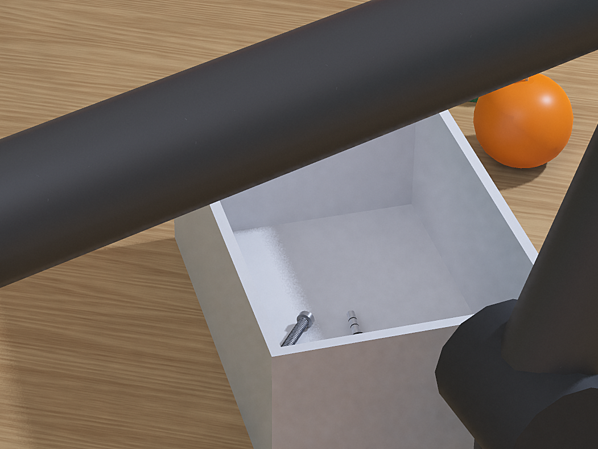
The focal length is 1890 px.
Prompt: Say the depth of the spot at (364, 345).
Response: Approximately 1195 mm.

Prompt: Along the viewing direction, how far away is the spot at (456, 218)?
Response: Approximately 1409 mm.

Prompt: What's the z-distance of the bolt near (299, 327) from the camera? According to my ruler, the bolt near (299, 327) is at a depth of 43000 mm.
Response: I think there's been a mix-up: it looks like 1374 mm, not 43000 mm.

